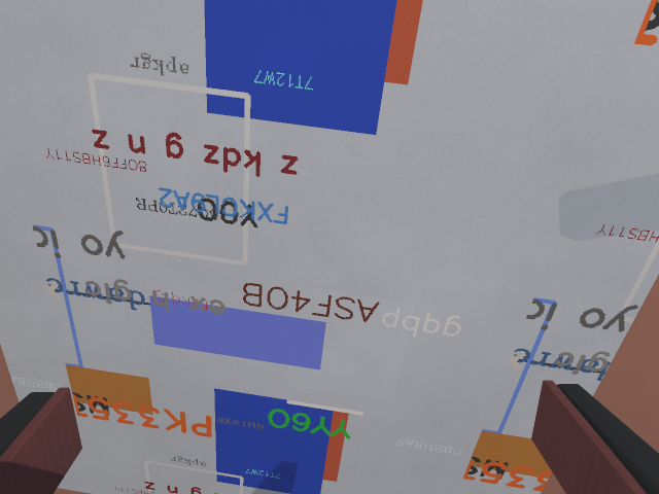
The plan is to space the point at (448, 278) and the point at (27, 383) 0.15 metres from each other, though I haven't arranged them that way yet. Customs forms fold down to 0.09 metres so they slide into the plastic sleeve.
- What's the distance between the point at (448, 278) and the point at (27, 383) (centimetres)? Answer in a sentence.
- It comes to 16.5 cm.
